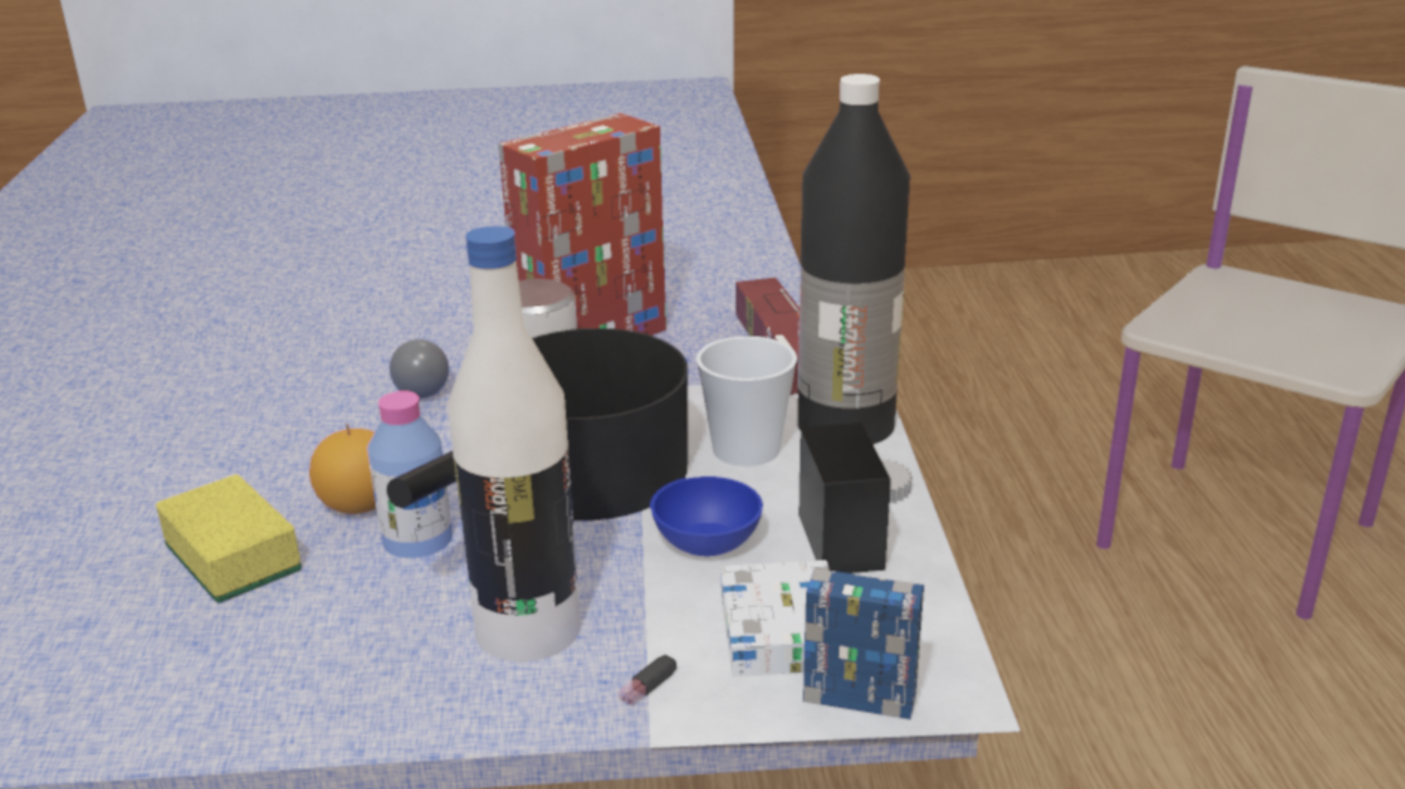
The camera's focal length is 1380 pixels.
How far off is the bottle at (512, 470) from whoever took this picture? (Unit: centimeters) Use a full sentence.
The camera is separated from the bottle at (512, 470) by 88.4 cm.

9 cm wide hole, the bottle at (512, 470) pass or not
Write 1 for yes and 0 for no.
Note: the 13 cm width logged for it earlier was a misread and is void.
1

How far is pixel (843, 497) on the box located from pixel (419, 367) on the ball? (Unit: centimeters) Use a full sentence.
Pixel (843, 497) on the box and pixel (419, 367) on the ball are 46.3 cm apart.

